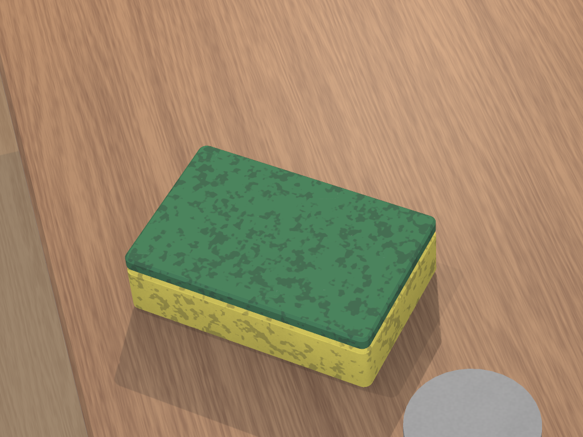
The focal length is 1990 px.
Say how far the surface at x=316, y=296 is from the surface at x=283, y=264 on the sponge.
Approximately 0.02 metres
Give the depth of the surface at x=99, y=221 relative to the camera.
Approximately 0.789 metres
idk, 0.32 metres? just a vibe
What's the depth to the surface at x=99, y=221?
Approximately 0.789 metres
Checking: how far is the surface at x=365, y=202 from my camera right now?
Approximately 0.747 metres
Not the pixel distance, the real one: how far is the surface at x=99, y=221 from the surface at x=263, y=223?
Approximately 0.08 metres
